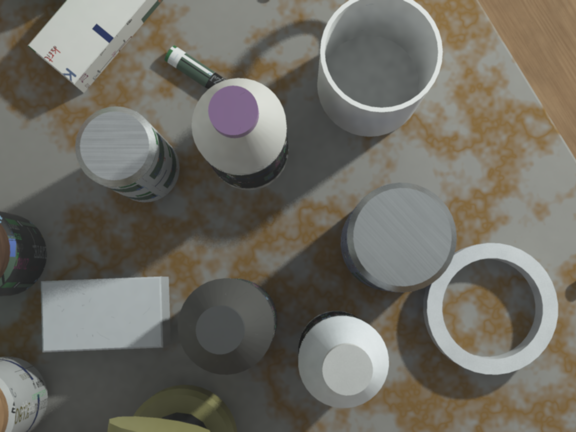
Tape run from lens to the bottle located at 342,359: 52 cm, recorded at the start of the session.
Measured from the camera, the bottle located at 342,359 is 52 cm away.
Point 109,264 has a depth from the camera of 69 cm.
